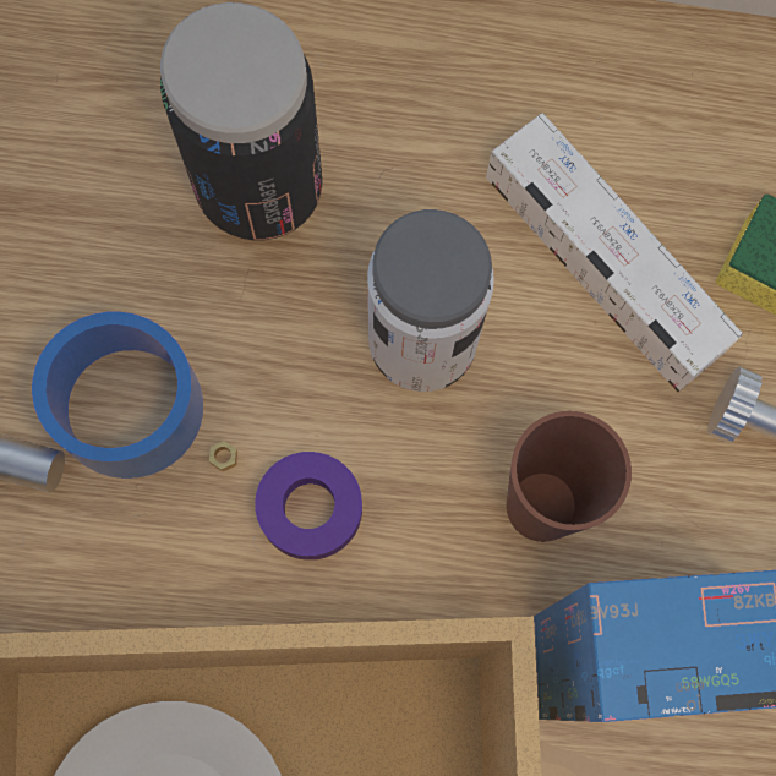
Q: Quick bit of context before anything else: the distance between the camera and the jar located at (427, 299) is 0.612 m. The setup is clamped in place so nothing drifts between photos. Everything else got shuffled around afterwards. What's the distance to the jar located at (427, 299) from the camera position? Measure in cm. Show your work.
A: Distance = 61.2 cm (given)
Answer: 61.2 cm
